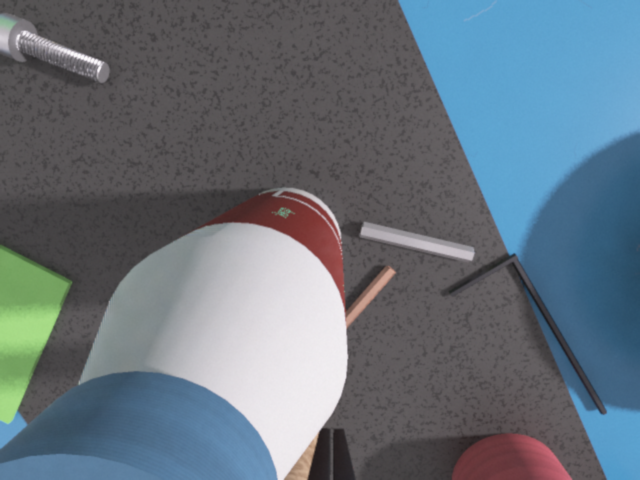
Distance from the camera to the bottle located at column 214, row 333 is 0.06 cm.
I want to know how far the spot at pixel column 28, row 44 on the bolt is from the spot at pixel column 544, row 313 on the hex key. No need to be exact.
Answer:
Around 0.23 m
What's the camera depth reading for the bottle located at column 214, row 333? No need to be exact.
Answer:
I think there's been a mix-up: it looks like 0.06 m, not 0.06 cm.
